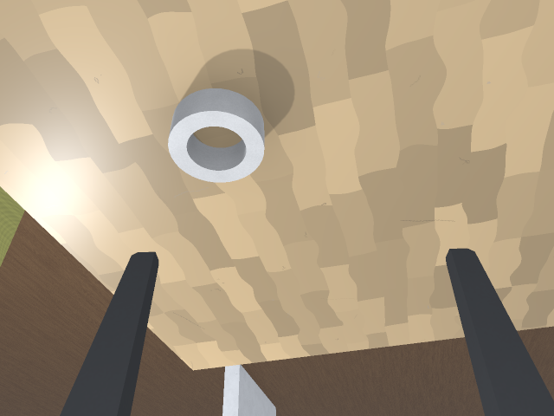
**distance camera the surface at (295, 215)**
The surface at (295, 215) has a depth from the camera of 12.7 inches.

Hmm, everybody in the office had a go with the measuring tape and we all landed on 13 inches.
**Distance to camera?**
The camera depth at the surface at (295, 215) is 13 inches.

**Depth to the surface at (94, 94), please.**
The surface at (94, 94) is at a depth of 9.8 inches.

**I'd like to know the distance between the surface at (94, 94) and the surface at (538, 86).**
The surface at (94, 94) and the surface at (538, 86) are 9.5 inches apart.

